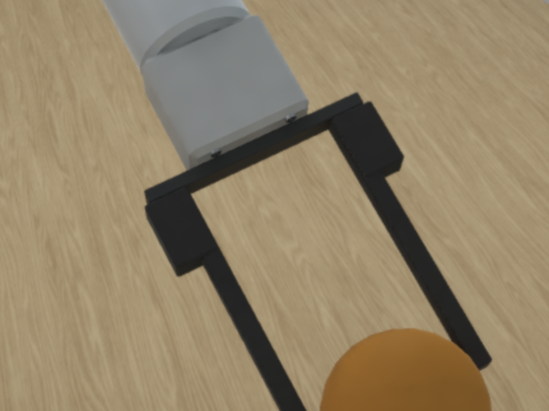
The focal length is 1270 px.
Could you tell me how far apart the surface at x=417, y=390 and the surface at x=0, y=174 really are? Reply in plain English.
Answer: From the surface at x=417, y=390 to the surface at x=0, y=174 it is 237.6 cm.
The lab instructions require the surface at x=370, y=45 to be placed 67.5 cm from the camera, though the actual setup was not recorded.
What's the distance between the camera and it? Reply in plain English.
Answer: Seen from the camera, the surface at x=370, y=45 lies at a depth of 339 cm.
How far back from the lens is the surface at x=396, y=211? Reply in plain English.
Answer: Measured from the camera, the surface at x=396, y=211 is 51 cm away.
